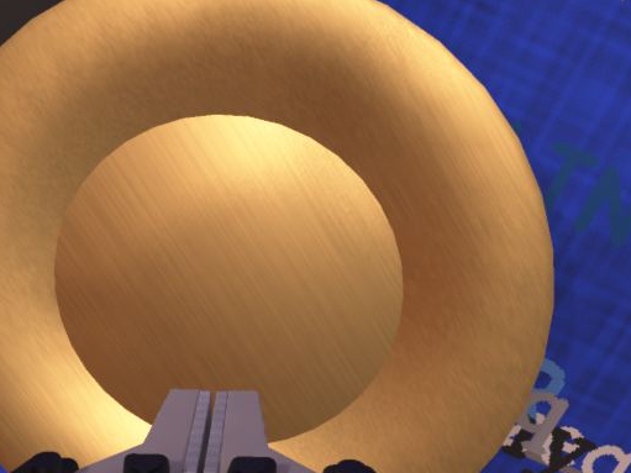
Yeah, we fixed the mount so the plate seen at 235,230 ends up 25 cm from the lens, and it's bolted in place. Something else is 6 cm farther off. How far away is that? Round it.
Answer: 31 cm
